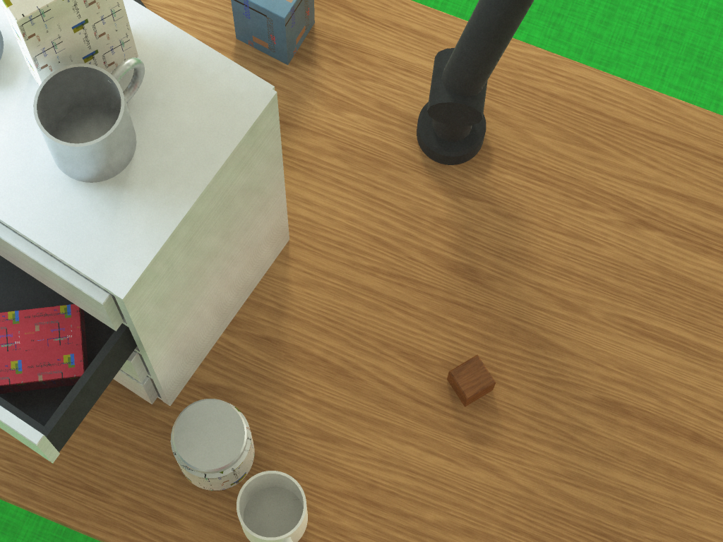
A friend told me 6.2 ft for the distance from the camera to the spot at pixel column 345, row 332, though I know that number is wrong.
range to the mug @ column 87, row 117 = 4.7 ft.
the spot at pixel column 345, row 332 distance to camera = 5.9 ft.
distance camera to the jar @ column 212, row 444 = 5.4 ft.
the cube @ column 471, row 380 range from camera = 5.7 ft.
